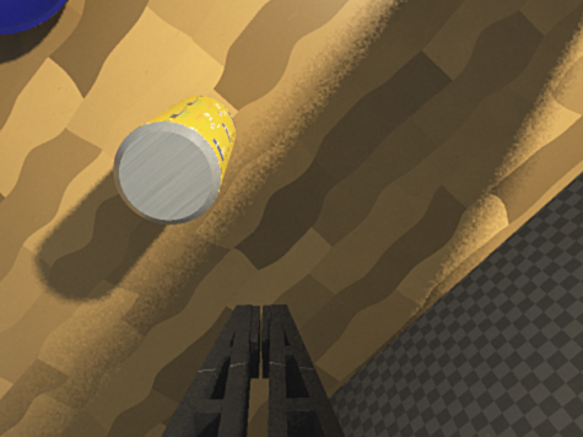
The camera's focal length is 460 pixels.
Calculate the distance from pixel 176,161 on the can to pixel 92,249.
~0.198 m.
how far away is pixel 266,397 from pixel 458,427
~0.19 m.
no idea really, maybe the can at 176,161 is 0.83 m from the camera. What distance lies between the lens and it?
~0.222 m.
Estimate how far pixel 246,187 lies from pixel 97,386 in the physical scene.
~0.237 m.
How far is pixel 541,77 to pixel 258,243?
~0.254 m.
